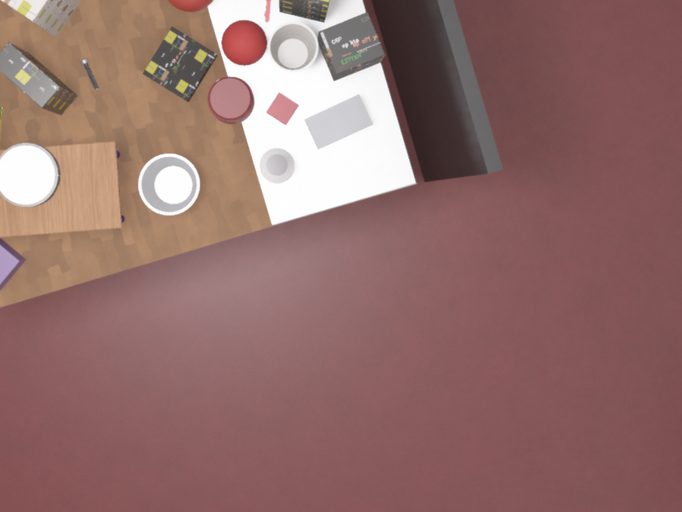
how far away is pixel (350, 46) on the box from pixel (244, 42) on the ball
0.16 m
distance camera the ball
2.24 m
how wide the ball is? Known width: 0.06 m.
0.06 m
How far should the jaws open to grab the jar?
0.06 m
